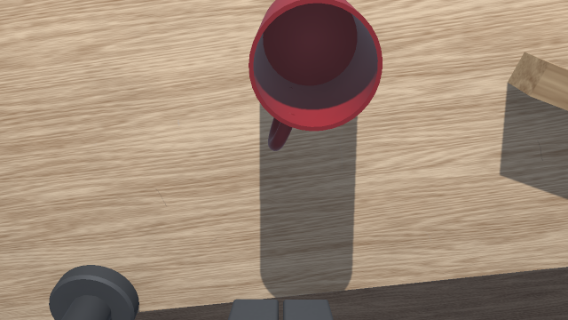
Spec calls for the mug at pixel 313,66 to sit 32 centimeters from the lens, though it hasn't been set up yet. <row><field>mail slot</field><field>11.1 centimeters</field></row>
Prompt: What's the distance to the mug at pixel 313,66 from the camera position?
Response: ~41 centimeters

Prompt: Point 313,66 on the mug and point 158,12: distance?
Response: ~13.8 centimeters

